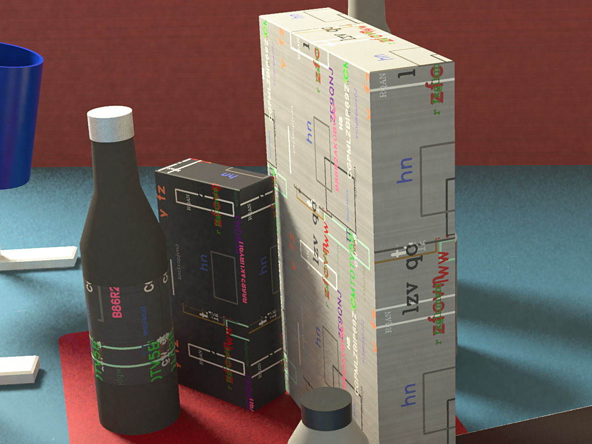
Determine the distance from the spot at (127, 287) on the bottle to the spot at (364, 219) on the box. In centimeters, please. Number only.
20.3
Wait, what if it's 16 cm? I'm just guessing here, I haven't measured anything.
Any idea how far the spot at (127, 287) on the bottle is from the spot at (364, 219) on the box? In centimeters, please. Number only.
20.3
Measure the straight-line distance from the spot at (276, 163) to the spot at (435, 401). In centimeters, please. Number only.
21
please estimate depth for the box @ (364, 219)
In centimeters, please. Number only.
73.5
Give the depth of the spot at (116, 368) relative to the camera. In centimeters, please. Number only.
87.9
